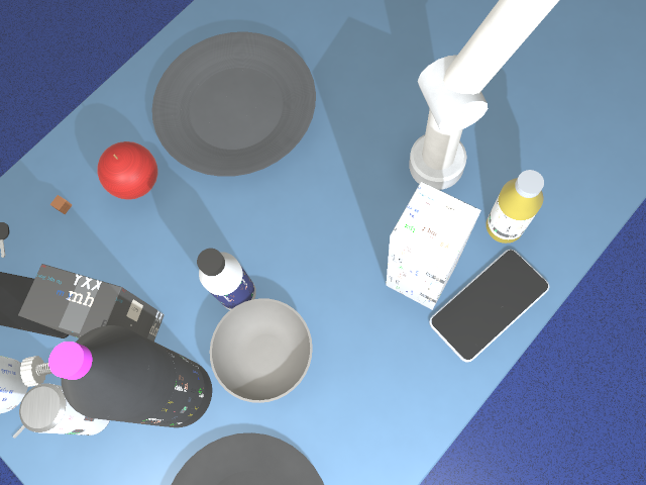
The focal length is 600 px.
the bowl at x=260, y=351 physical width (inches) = 5.2
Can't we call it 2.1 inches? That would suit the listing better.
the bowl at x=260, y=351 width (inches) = 5.2
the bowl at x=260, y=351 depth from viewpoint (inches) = 31.4
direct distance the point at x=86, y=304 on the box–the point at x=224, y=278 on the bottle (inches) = 6.2
